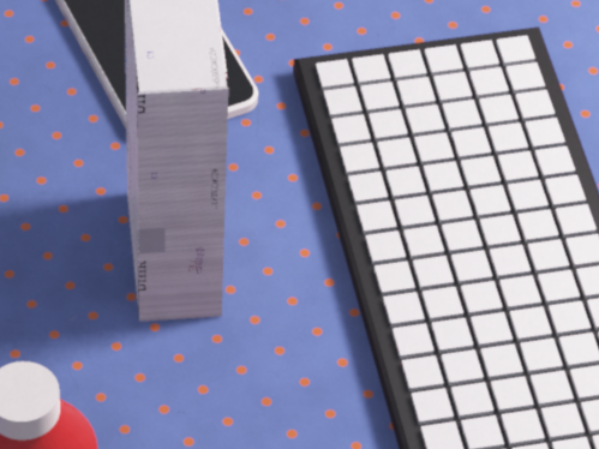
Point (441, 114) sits 141.8 centimeters from the camera.
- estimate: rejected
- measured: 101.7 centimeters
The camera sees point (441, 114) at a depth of 101.7 centimeters.
